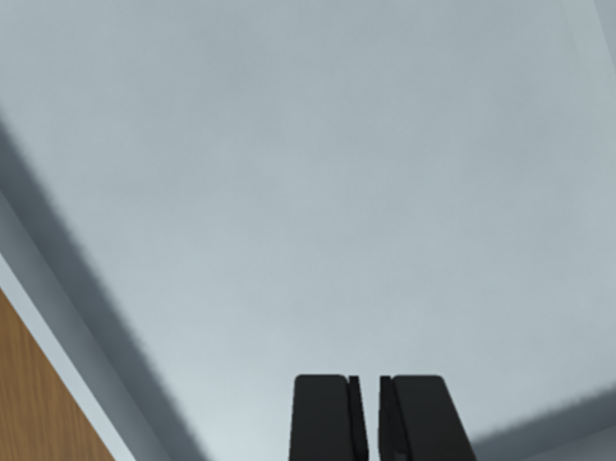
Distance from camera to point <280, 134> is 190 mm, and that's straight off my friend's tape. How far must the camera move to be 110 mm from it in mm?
80
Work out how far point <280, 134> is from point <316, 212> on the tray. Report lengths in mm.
30
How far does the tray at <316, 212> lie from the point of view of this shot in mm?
197
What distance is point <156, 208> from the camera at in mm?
198
